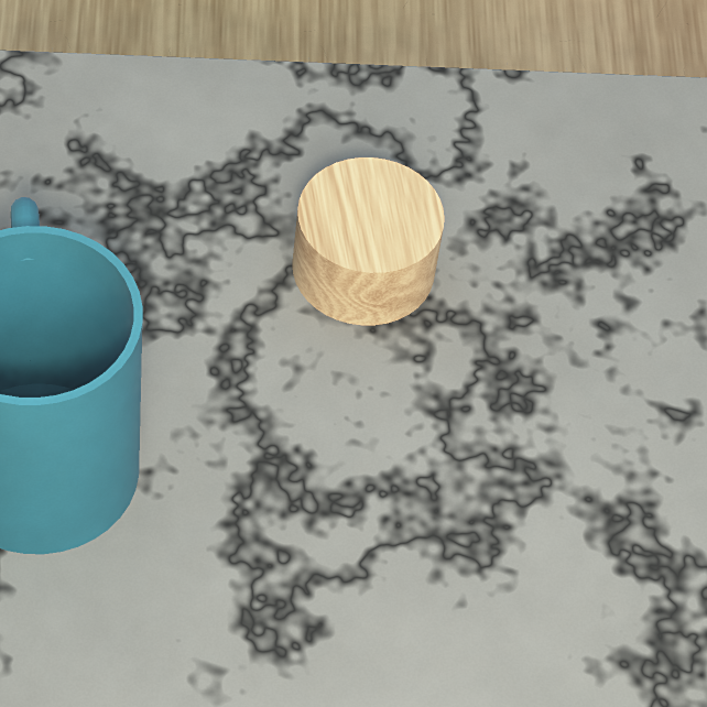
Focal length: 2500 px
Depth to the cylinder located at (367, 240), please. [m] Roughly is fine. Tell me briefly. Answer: The depth is 0.94 meters.
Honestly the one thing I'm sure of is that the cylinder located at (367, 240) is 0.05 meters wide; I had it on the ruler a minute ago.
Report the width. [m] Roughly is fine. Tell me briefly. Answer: From what you told me, 0.05 meters.
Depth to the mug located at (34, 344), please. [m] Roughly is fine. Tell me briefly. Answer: The depth is 0.85 meters.
